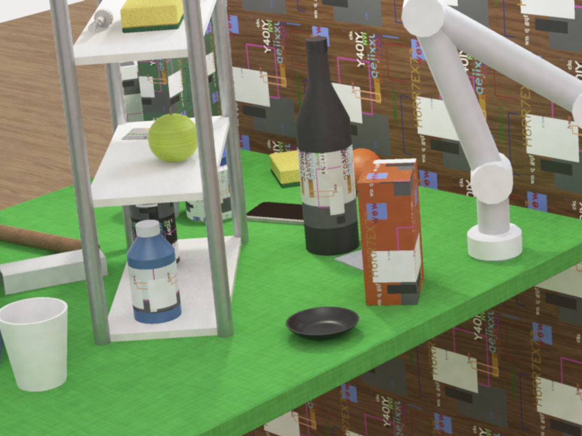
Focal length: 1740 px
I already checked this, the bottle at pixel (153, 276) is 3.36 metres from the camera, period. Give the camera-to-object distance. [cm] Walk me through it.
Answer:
Depth = 336.0 cm (from the question)
Answer: 336.0 cm
